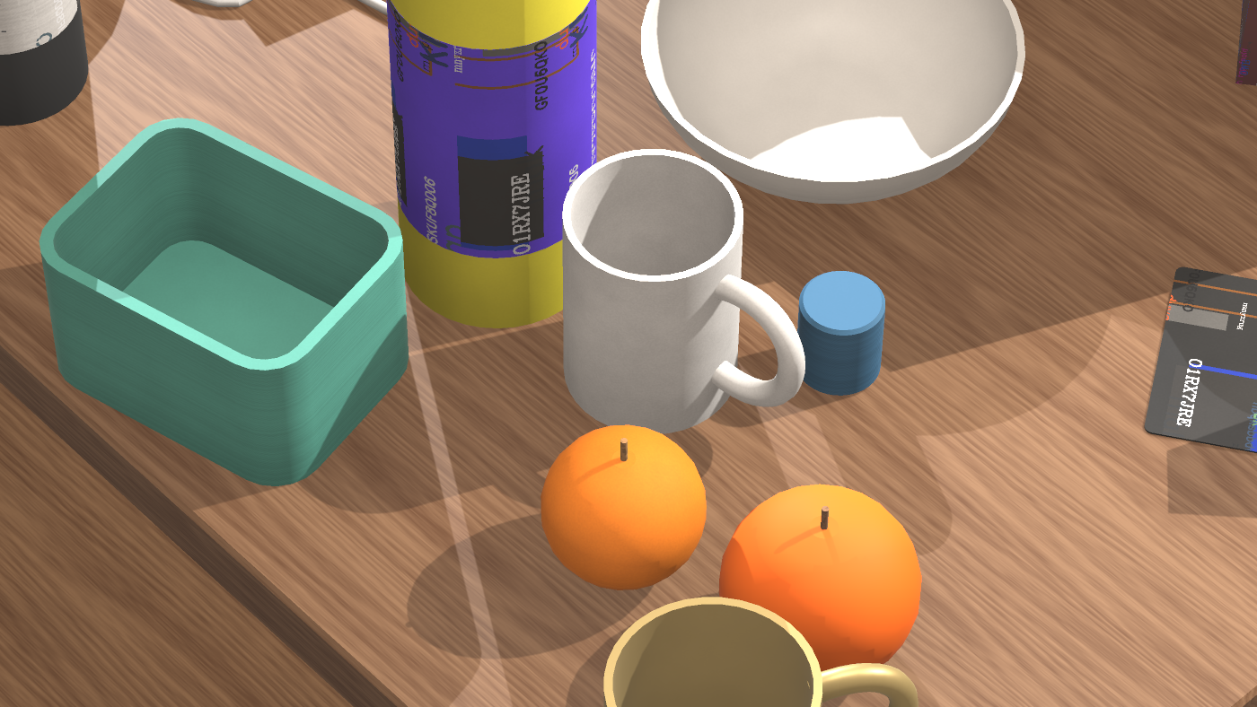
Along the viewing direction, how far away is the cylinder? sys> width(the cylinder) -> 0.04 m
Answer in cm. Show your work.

True size = 4.0 cm (given)
Endpoints: (797, 330), (882, 335)
Size in pixels = √((882 - 797)² + (335 - 330)²) = 85 px
Focal length ≈ 4080 px
Depth = focal length · true size / size in pixels = 4080 · 4.0 / 85 = 192.0 cm
